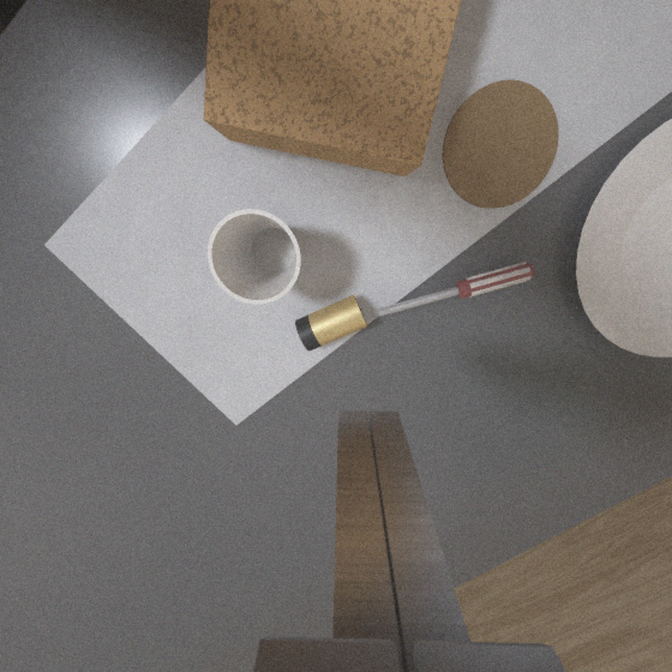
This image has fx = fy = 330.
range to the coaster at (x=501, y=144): 28.1 centimetres.
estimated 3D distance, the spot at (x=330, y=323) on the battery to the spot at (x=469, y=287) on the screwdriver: 13.2 centimetres.
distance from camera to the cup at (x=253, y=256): 31 centimetres.
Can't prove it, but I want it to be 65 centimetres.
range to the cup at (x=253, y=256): 31 centimetres.
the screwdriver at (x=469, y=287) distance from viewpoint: 30.6 centimetres.
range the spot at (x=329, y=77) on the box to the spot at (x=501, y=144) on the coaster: 15.7 centimetres.
